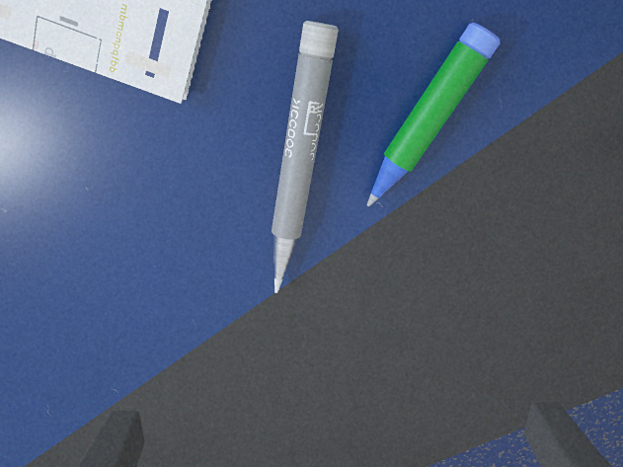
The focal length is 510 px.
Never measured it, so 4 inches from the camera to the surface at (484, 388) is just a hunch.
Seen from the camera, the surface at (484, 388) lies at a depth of 11 inches.
